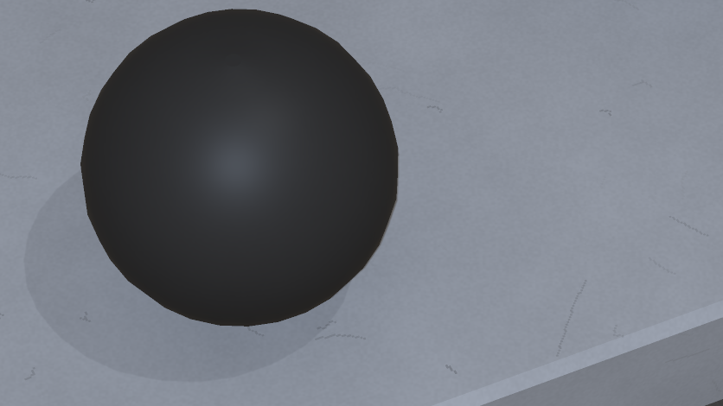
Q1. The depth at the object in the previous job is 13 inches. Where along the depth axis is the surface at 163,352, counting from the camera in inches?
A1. About 18 inches

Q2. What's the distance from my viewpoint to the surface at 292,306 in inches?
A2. About 17 inches

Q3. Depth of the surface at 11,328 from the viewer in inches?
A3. About 18 inches

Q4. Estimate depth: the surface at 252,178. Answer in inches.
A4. About 16 inches

